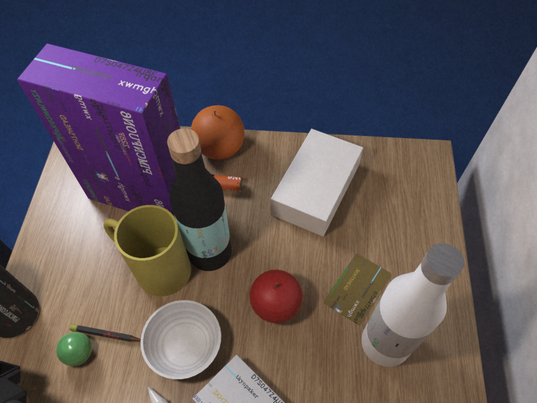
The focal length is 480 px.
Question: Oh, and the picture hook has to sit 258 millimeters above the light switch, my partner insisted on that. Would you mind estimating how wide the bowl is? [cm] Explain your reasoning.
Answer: Distance ≈ 57.1 cm
Edge pixels: (140, 339), (220, 339)
Apparent size = 220 − 140 = 80 px
Physical size = distance × apparent size / focal length = 57.1 × 80 / 480 = 9.5 cm
